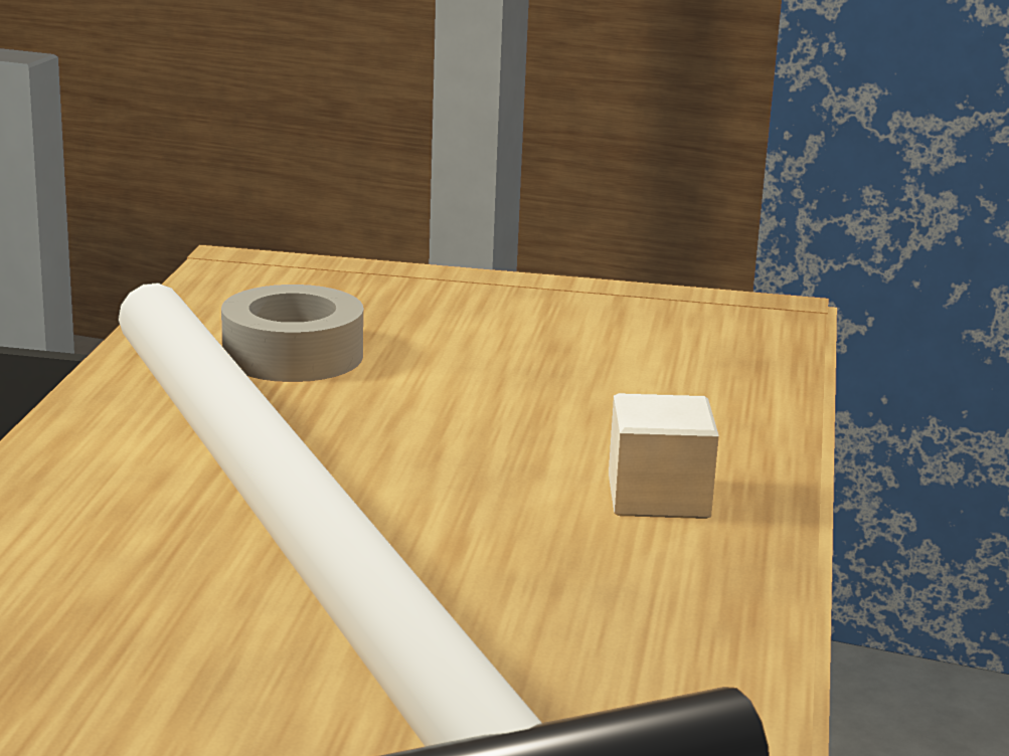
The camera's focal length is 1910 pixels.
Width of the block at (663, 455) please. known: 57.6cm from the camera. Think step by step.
Distance ≈ 57.6 cm (as stated)
Edge pixels: (610, 454), (717, 457)
Span in pixels = √((717 - 610)² + (457 - 454)²) = 107 px
Real span = distance · span in pixels / focal length = 57.6 · 107 / 1910 = 3.2 cm
